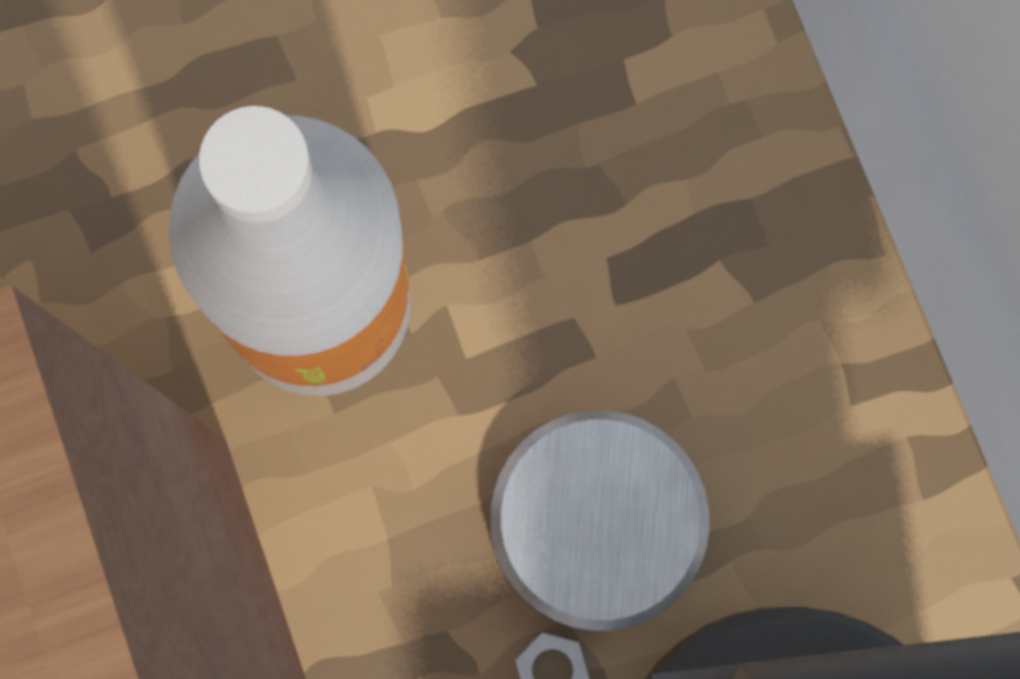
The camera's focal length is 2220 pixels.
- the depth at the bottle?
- roughly 26.7 inches
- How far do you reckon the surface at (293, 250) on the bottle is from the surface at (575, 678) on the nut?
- roughly 10.9 inches
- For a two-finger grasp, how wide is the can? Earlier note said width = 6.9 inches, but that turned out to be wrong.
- roughly 3.3 inches
